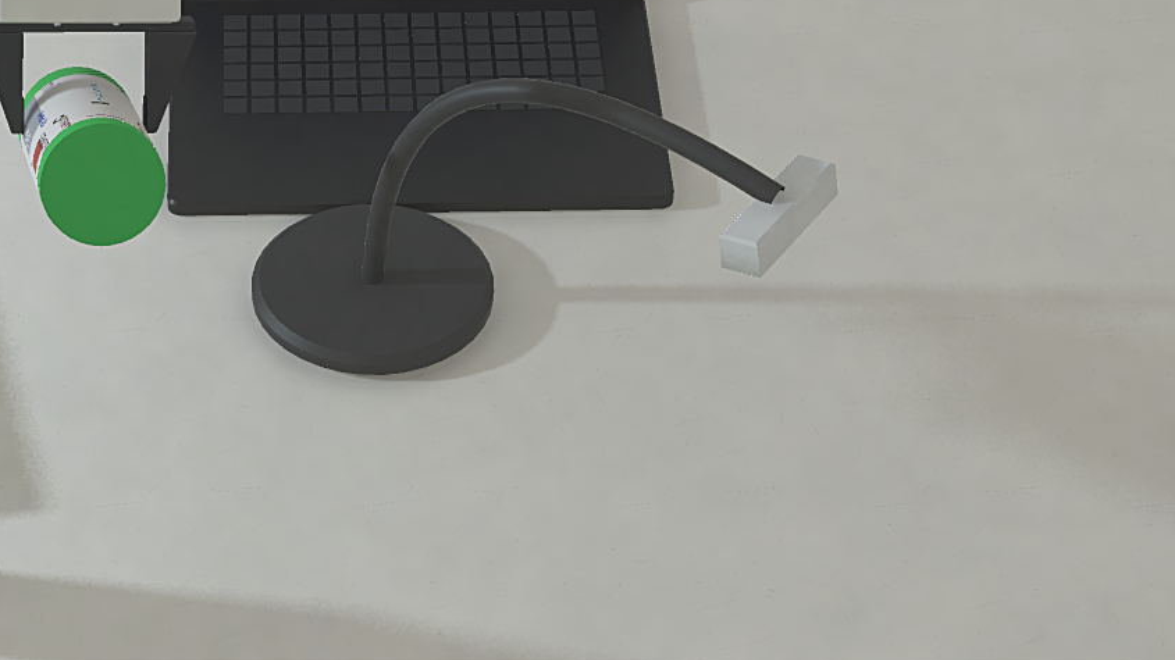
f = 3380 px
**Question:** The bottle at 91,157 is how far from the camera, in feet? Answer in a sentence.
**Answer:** The camera depth at the bottle at 91,157 is 6.1 feet.

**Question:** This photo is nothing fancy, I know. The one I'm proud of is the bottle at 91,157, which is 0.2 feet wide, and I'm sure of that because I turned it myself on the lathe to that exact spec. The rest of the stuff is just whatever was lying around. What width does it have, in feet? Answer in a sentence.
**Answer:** The bottle at 91,157 has a width of 0.2 feet.

